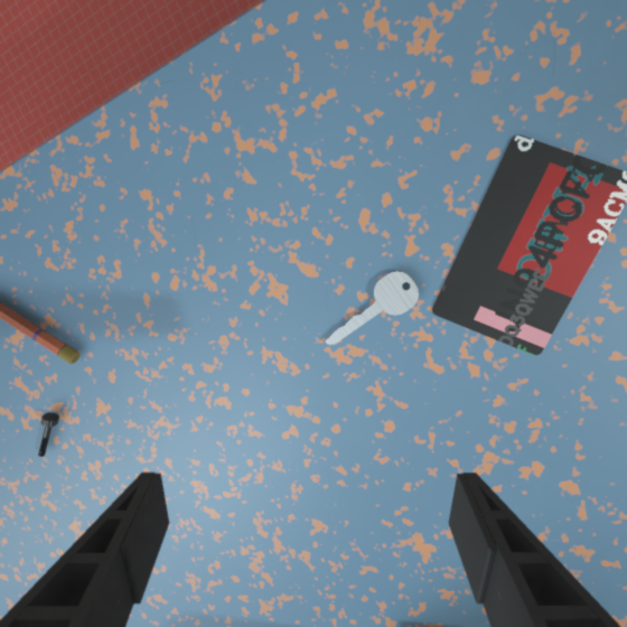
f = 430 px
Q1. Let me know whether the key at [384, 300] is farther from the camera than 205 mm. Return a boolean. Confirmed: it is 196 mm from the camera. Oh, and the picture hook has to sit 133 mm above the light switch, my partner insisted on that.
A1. false

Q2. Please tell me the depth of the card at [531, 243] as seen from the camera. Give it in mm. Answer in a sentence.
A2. The camera sees the card at [531, 243] at a depth of 181 mm.

